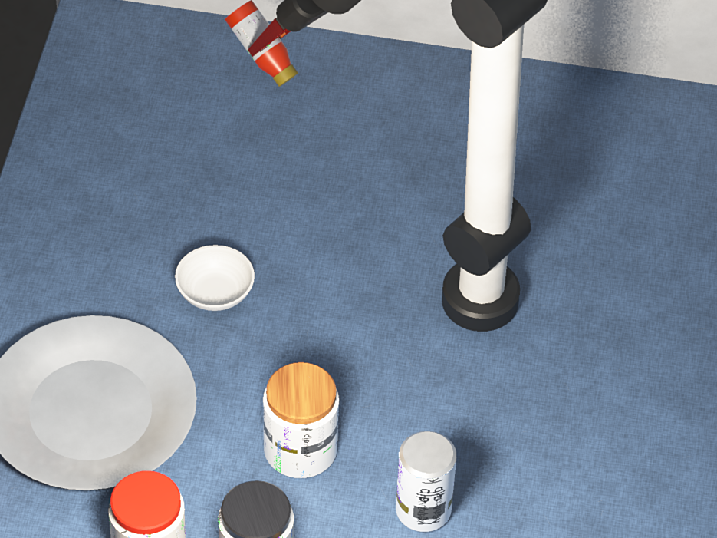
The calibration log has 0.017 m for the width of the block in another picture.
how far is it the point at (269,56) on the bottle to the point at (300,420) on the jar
It comes to 0.5 m.
